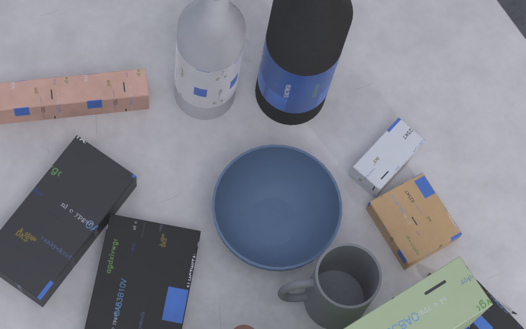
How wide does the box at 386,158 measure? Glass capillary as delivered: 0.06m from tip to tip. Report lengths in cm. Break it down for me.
Distance ≈ 158.5 cm
Edge pixels: (373, 145), (400, 170)
Size in the image = √((400 - 373)² + (170 - 145)²) = 37 px
Focal length ≈ 1320 px
Physical size = distance × size in the image / focal length = 158.5 × 37 / 1320 = 4.4 cm
